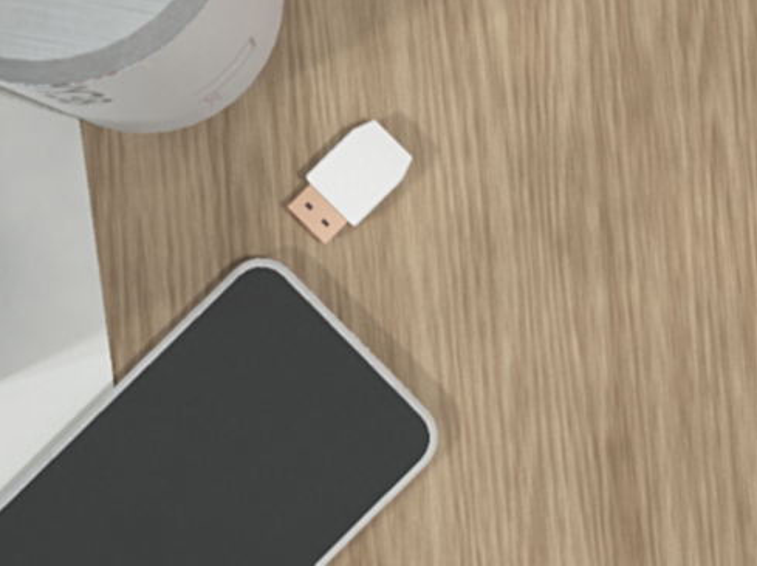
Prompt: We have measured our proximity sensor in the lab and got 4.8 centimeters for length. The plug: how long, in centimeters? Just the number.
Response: 3.2

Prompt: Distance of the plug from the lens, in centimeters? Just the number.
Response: 31.9

